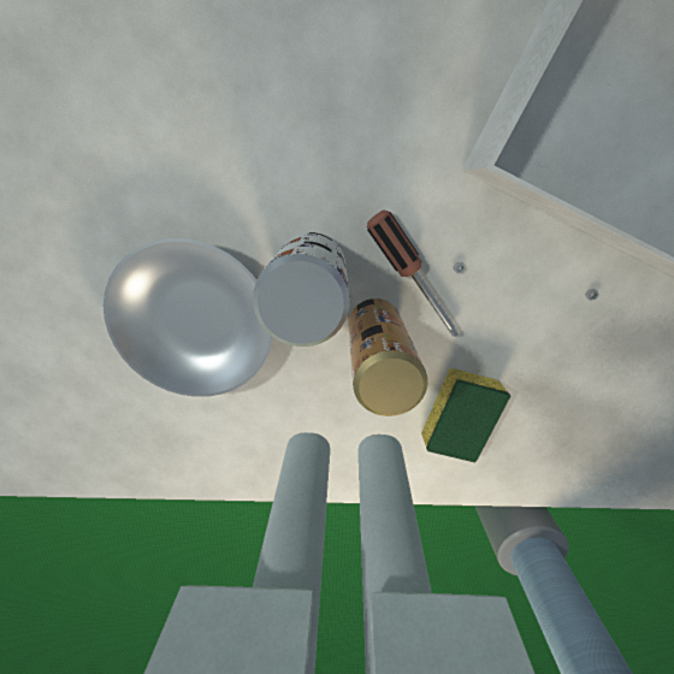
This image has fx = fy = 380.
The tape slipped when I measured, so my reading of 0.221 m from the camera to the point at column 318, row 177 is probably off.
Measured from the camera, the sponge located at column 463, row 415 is 0.395 m away.
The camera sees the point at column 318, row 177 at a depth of 0.339 m.
